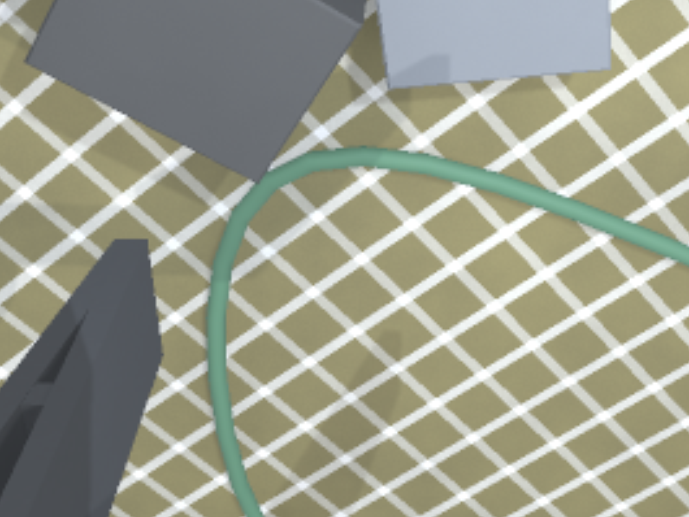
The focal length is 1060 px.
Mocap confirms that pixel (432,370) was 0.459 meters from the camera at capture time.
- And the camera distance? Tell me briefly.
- Measured from the camera, pixel (432,370) is 0.459 meters away.
